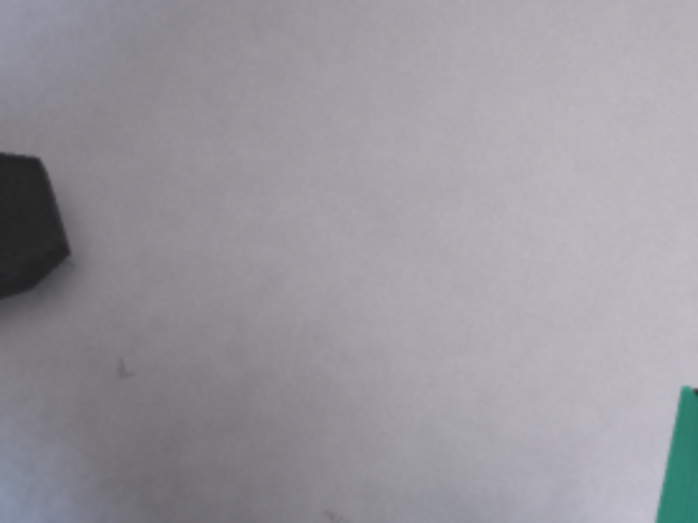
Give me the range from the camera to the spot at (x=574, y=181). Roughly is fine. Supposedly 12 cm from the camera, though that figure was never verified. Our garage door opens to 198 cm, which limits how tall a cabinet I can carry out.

15 cm

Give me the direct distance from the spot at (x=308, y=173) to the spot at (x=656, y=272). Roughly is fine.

5 cm

